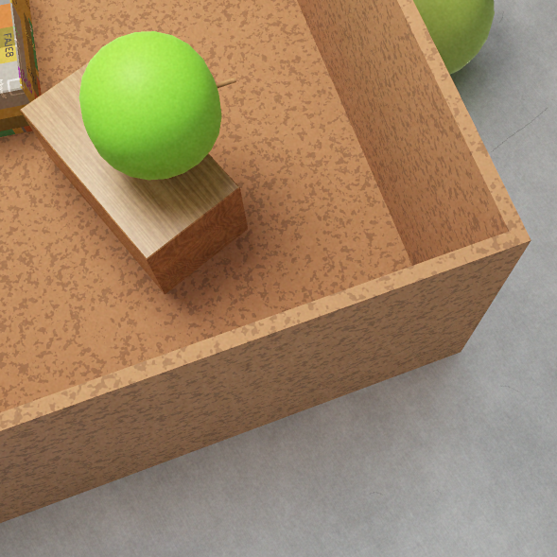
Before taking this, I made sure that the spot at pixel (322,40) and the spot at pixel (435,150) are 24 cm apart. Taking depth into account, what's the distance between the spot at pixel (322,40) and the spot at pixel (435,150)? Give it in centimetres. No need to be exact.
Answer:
Measured in 3D, the distance from the spot at pixel (322,40) to the spot at pixel (435,150) is 24 cm.
